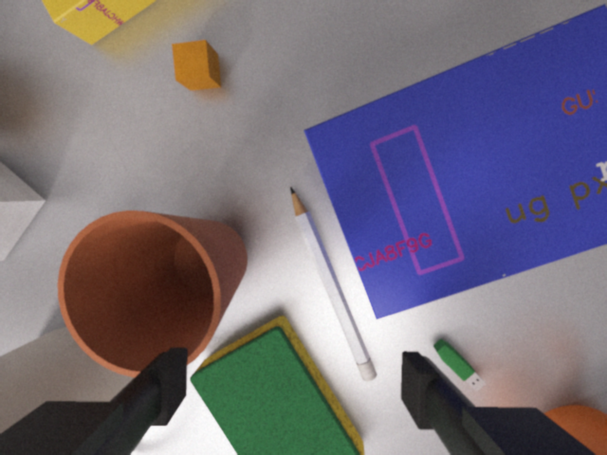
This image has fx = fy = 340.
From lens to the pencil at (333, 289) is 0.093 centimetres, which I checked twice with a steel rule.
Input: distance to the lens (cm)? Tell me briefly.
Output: Roughly 22.4 centimetres. The 0.093 centimetres figure must have the wrong number or unit.
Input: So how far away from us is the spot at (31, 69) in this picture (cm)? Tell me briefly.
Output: Roughly 24 centimetres from the viewpoint.
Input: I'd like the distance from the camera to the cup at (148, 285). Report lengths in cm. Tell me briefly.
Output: About 21.1 centimetres.
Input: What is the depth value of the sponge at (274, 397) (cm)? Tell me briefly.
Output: 22 centimetres or so.
